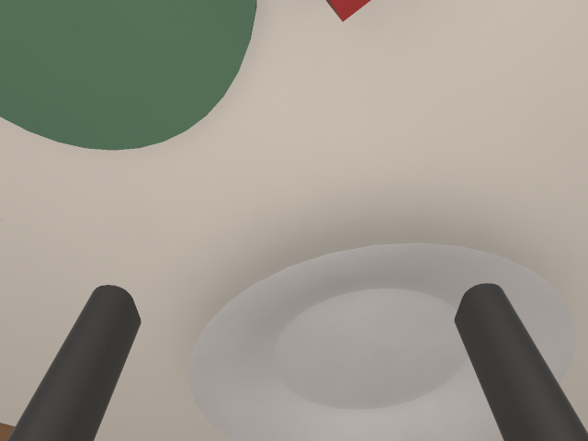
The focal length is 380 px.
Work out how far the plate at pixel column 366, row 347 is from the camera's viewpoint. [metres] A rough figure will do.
0.2m.
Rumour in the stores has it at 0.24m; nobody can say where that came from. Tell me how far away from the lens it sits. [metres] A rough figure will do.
0.2m.
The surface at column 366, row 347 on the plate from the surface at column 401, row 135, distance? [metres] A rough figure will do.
0.11m.
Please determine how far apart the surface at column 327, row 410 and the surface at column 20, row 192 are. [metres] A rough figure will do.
0.2m.
